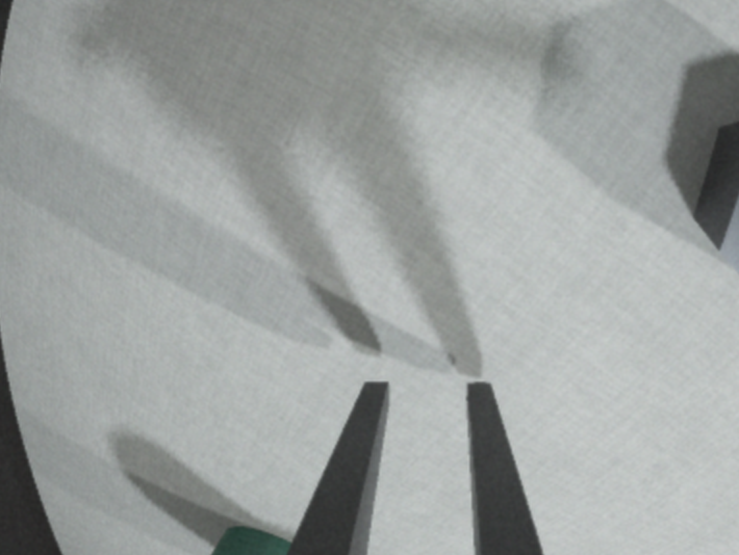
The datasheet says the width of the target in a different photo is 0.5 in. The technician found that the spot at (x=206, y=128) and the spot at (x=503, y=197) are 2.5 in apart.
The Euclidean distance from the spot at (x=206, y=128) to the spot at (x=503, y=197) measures 2.5 in.
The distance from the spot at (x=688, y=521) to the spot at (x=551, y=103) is 4.8 in.
